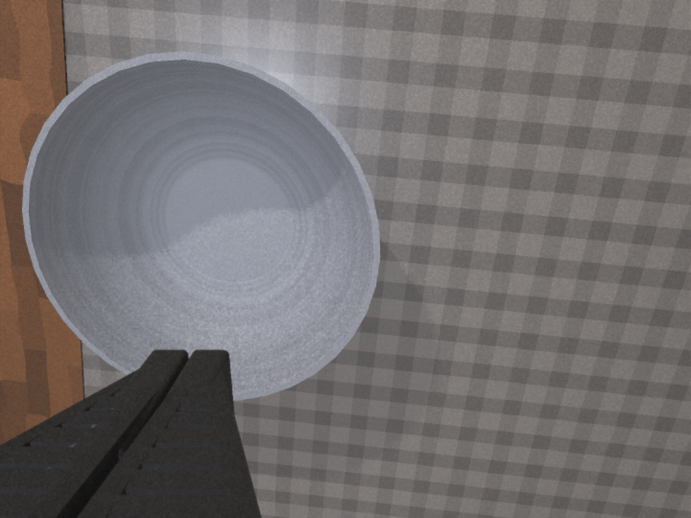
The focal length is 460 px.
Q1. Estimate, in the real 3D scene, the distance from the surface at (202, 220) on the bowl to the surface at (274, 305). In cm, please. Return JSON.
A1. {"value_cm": 6.2}

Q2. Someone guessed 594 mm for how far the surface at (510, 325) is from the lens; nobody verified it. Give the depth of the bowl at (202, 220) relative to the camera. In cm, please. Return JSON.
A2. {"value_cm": 25.3}

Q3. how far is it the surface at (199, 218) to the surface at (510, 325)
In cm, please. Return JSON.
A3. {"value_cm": 18.8}

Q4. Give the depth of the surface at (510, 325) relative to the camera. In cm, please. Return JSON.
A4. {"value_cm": 26.7}

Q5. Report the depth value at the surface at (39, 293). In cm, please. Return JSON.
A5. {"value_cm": 27.8}

